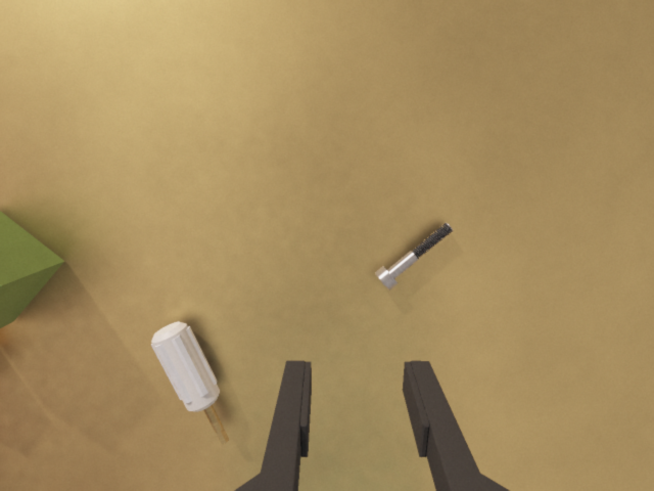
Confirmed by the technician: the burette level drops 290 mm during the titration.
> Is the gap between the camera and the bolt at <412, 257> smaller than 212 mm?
No.
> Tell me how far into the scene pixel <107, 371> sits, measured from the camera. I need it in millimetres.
About 279 mm from the camera.
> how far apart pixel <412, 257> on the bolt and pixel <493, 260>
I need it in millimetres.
It's about 60 mm.
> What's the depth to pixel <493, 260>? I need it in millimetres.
About 277 mm.
